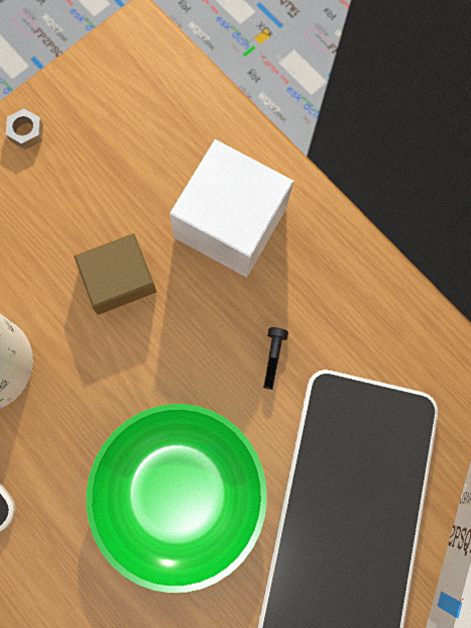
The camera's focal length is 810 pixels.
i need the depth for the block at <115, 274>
44.1 cm
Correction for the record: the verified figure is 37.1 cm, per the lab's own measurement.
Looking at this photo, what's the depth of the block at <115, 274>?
37.1 cm
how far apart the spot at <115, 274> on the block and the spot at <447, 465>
17.5 cm
